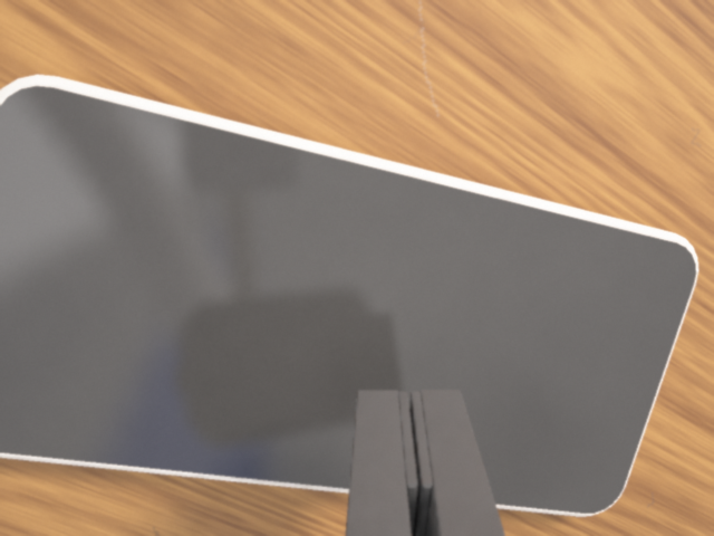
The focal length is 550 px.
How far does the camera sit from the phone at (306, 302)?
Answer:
0.117 meters
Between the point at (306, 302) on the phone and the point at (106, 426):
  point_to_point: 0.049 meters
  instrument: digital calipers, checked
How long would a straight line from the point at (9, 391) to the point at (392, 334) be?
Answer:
0.079 meters
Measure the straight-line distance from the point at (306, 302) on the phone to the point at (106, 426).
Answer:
0.049 meters
